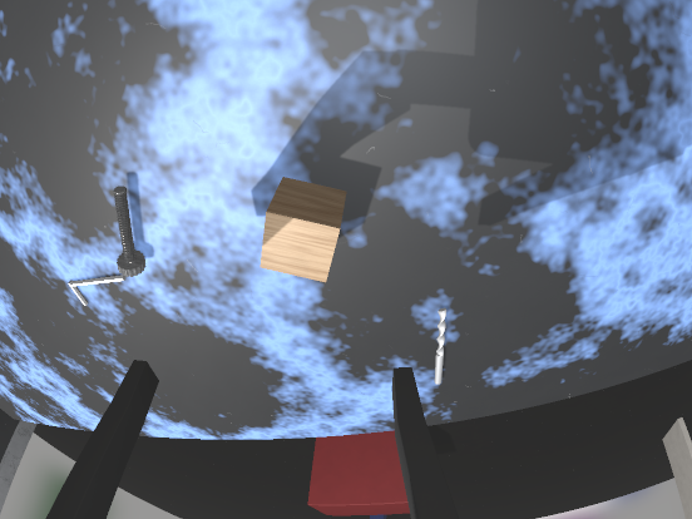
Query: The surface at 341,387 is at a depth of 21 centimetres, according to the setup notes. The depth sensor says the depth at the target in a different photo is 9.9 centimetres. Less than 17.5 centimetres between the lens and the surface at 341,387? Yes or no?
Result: no
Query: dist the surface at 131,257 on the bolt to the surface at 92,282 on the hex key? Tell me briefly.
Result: 4.8 centimetres
